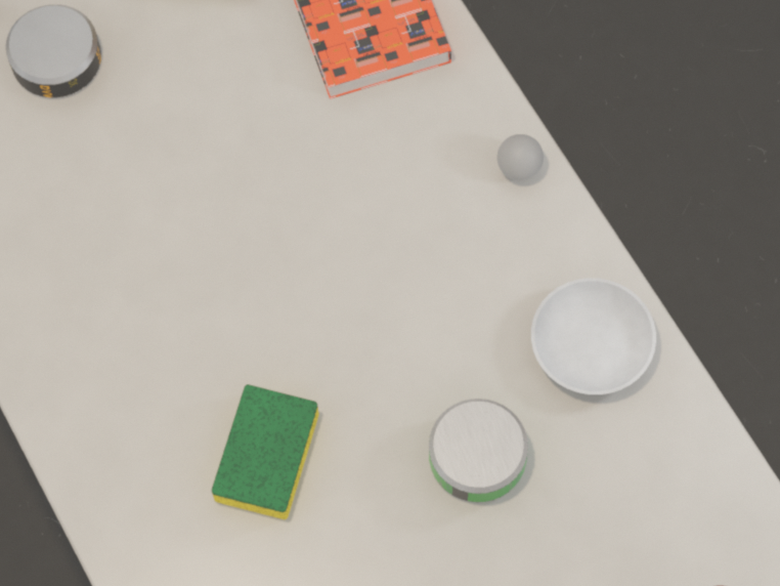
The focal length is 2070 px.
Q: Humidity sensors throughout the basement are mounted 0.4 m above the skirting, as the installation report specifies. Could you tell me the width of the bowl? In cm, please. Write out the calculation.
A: Depth ~ 182.6 cm
Edge pixels: (531, 336), (655, 336)
Span in pixels = 655 - 531 = 124 px
Actual span = depth * span in pixels / focal length = 182.6 * 124 / 2070 = 10.9 cm
